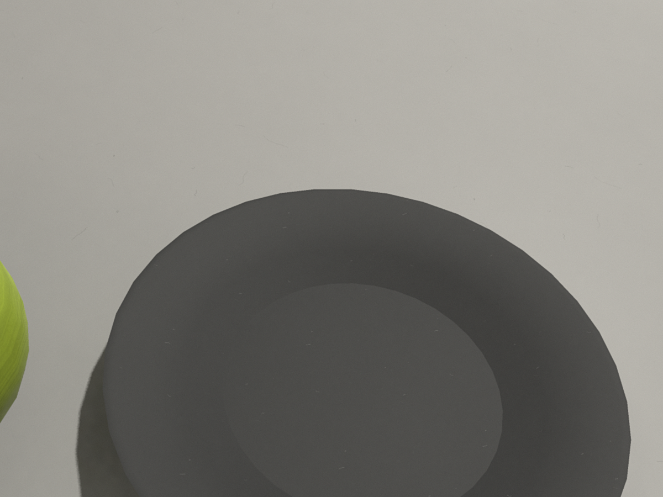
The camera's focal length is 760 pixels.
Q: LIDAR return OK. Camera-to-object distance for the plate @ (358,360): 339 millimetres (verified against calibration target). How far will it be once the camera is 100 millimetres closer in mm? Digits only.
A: 239
